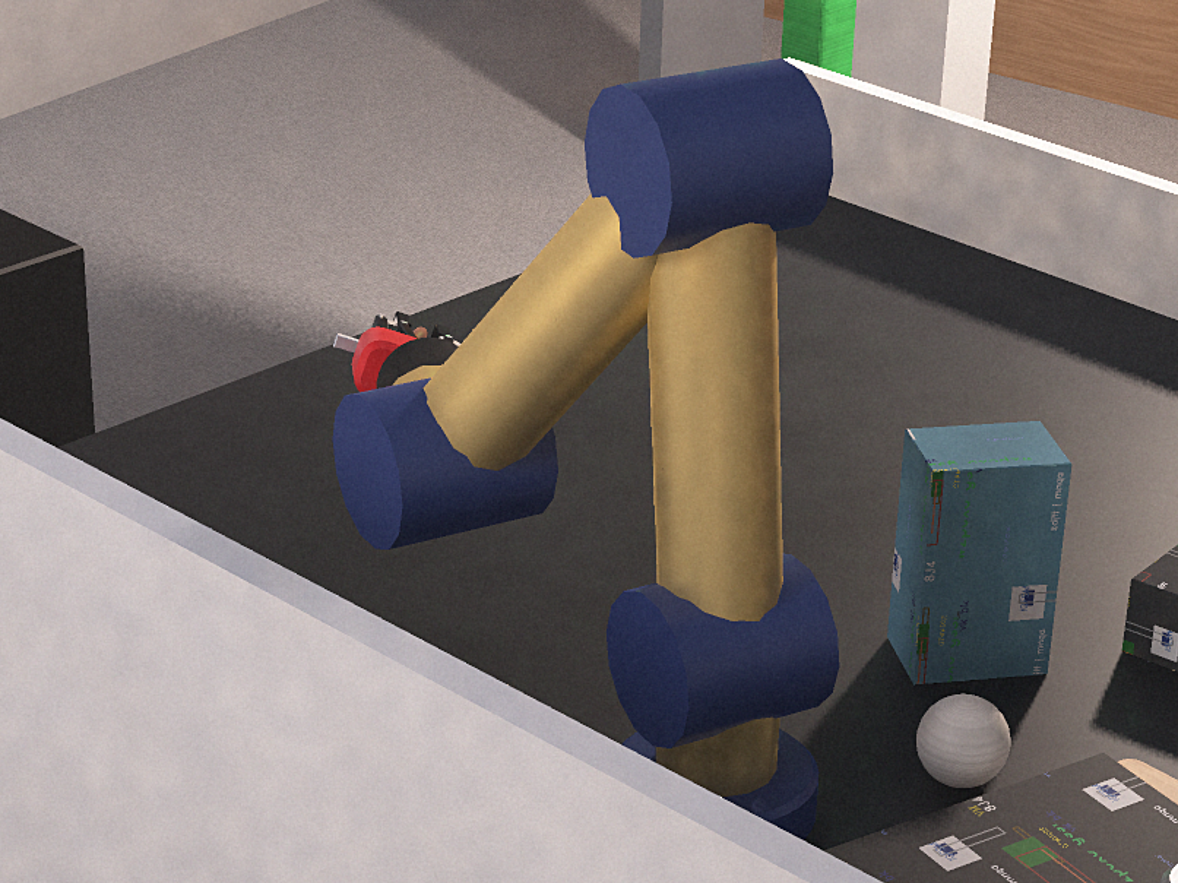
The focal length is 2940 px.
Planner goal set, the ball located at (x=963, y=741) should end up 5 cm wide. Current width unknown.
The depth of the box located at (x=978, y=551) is 185 cm.
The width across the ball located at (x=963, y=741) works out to 6 cm.
